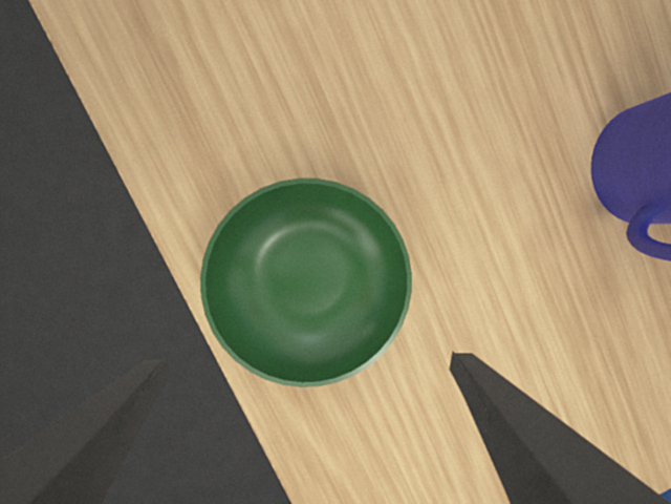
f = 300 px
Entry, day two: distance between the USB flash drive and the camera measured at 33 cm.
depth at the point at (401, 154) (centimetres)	20.4
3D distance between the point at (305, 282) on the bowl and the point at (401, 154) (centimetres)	10.9
